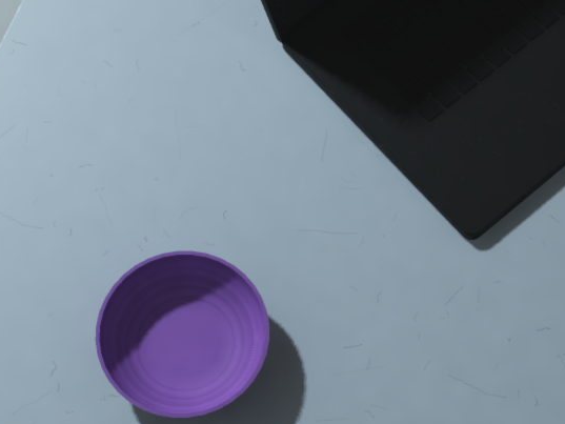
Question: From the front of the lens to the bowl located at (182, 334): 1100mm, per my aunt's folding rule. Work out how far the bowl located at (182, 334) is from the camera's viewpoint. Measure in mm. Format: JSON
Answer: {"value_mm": 1100}

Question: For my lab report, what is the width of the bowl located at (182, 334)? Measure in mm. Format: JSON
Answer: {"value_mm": 133}

